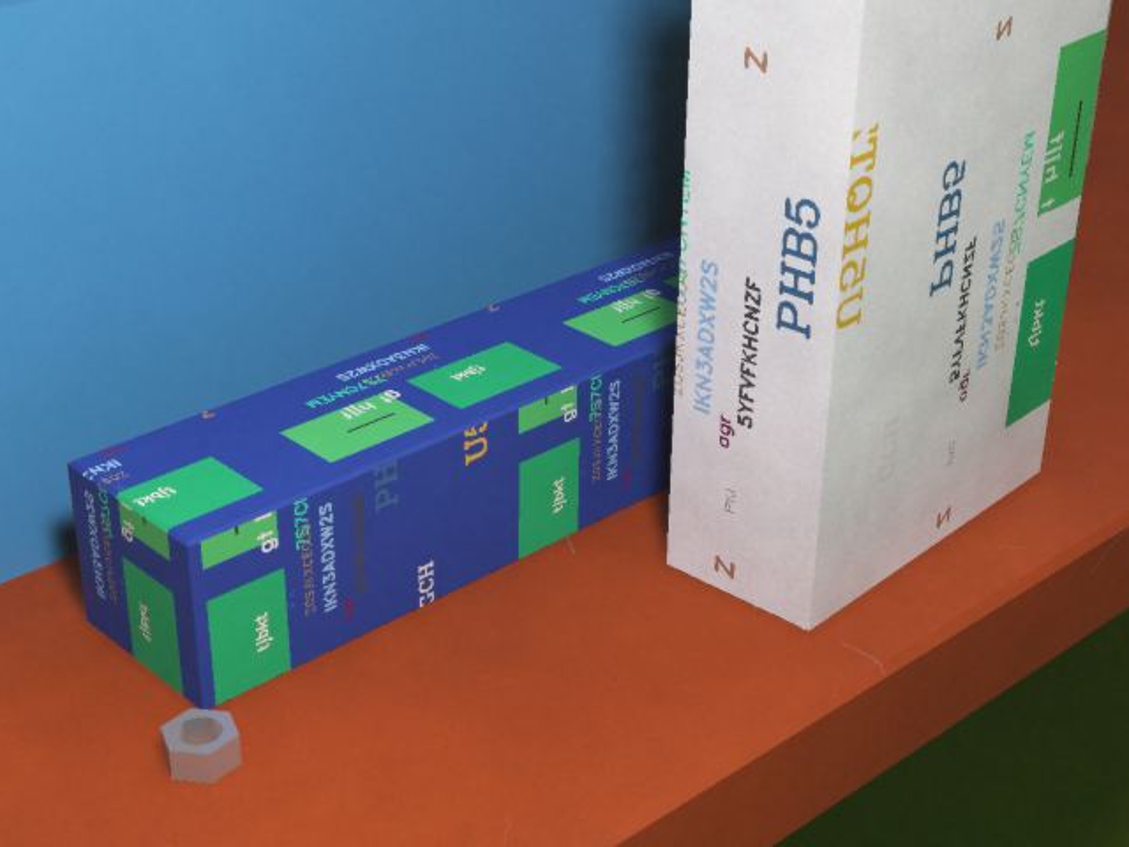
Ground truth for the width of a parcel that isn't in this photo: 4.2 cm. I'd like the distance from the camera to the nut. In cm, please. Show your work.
Physical size ≈ 1.4 cm
Edge pixels: (162, 748), (239, 742)
Apparent size = √((239 - 162)² + (748 - 742)²) = 77 px
Focal length ≈ 1860 px
Depth = focal length × physical size / apparent size = 1860 × 1.4 / 77 = 33.8 cm
